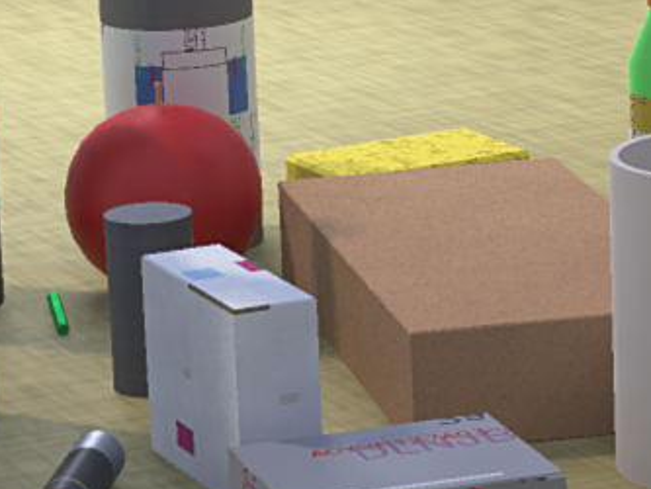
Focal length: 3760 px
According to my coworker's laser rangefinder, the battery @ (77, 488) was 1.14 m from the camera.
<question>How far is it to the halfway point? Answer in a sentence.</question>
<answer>That comes to 0.57 m.</answer>
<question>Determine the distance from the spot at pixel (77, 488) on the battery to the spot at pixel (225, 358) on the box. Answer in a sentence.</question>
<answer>The 3D distance between the spot at pixel (77, 488) on the battery and the spot at pixel (225, 358) on the box comes to 0.06 m.</answer>
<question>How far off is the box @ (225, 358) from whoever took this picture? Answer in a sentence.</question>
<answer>In camera coordinates, the box @ (225, 358) has a depth of 1.15 m.</answer>
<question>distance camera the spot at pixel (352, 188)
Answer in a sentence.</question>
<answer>The camera sees the spot at pixel (352, 188) at a depth of 1.4 m.</answer>
